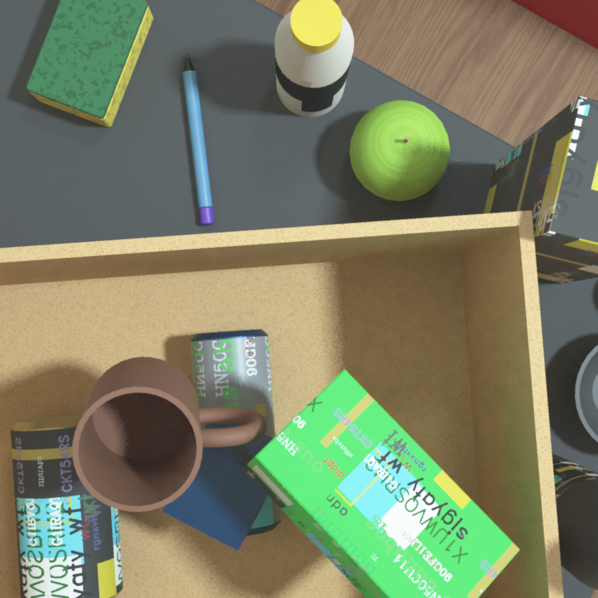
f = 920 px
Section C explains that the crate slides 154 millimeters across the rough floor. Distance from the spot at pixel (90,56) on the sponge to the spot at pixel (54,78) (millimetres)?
29 millimeters
